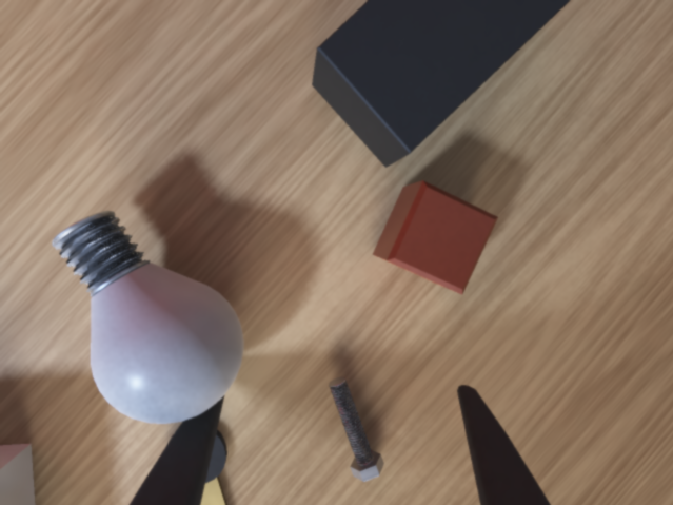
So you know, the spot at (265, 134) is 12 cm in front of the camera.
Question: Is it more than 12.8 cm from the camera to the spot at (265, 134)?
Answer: No

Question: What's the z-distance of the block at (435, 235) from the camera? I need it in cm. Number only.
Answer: 10.5

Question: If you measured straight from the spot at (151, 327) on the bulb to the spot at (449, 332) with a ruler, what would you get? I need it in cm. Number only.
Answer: 8.5

